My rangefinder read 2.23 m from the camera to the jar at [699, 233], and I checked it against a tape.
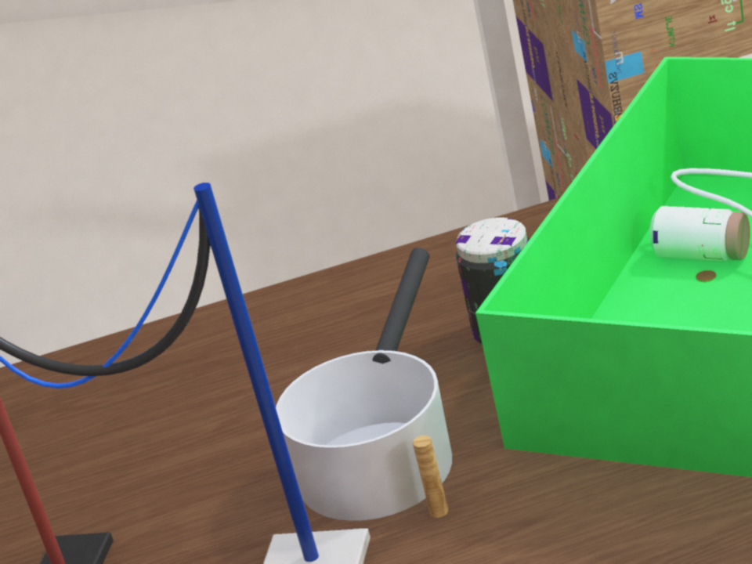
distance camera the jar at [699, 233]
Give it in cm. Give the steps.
Distance from the camera = 223.0 cm (given)
So the depth is 223.0 cm.
